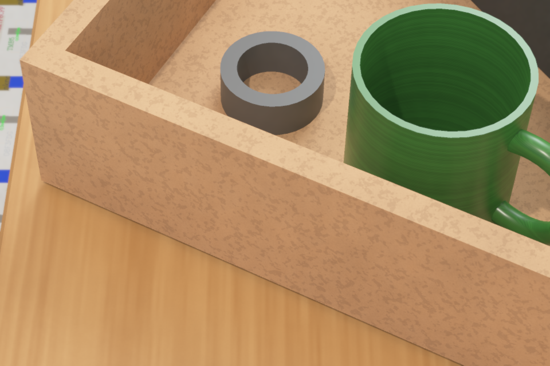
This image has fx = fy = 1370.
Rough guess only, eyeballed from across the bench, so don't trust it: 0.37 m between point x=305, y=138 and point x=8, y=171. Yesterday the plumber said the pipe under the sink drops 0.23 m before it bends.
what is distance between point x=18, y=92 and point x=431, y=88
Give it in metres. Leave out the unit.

1.3

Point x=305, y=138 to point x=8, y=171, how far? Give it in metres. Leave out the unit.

1.17

